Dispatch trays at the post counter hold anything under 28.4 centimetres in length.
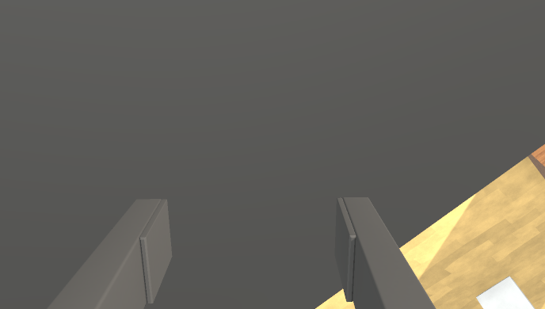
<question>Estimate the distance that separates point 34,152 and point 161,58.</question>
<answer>9.2 centimetres</answer>
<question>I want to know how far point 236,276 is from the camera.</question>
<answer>36 centimetres</answer>
